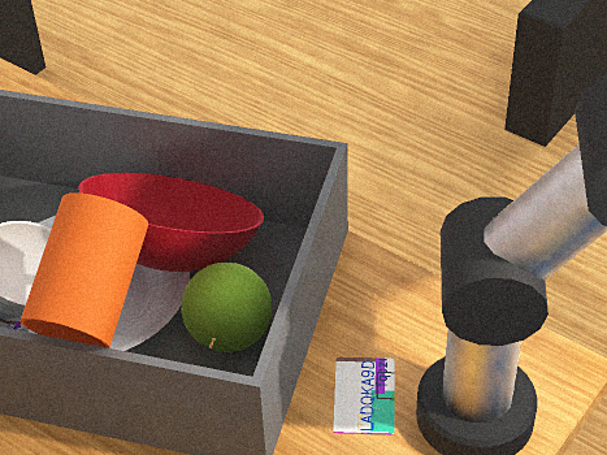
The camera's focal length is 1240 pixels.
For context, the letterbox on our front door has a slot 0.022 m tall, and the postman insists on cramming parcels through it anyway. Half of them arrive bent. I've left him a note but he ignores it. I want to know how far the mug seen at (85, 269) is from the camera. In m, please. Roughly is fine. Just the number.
0.99
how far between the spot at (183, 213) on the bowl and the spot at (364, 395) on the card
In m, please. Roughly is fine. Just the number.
0.28
